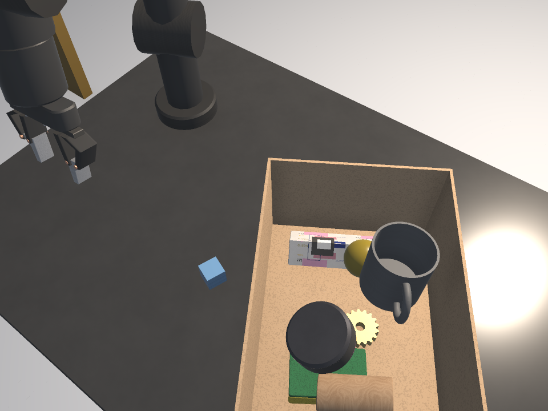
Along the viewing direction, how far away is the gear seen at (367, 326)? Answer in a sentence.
I'd estimate 73.2 centimetres.
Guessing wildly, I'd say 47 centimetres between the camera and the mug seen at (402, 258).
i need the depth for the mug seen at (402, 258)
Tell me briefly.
Approximately 69.7 centimetres.
